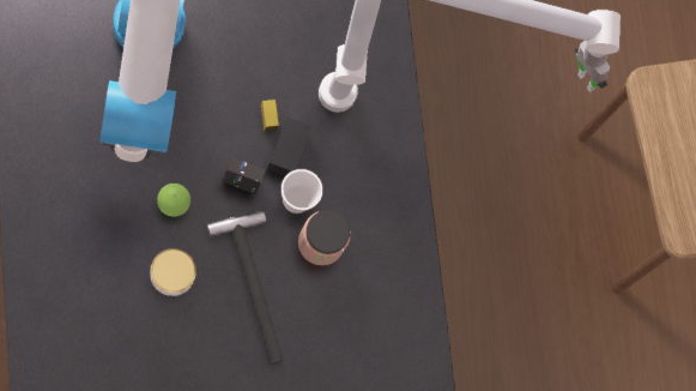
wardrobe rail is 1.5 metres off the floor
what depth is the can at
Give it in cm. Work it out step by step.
True size ~ 8.3 cm
Endpoints: (151, 265), (193, 279)
Apparent size = sqrt((193 - 151)**2 + (279 - 265)**2) = 44 px
Focal length ~ 2050 px
Distance = focal length * true size / apparent size = 2050 * 8.3 / 44 = 386.7 cm
